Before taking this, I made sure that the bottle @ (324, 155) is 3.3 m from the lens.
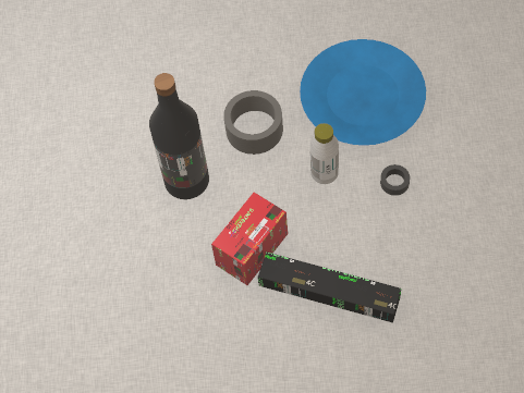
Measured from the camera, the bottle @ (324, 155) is 3.3 m away.
